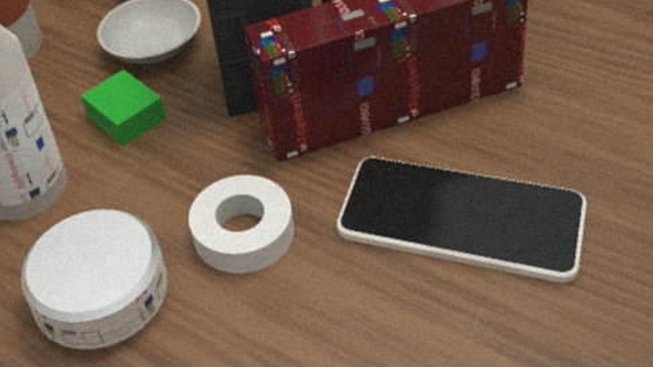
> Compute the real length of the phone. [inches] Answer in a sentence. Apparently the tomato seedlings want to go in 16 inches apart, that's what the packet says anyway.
That's around 5.5 inches.
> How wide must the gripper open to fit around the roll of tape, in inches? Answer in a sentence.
I'd say 2.5 inches.
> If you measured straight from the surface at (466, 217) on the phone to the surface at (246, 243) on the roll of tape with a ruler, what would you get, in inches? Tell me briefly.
~5.4 inches
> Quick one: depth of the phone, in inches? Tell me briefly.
Around 22.4 inches.
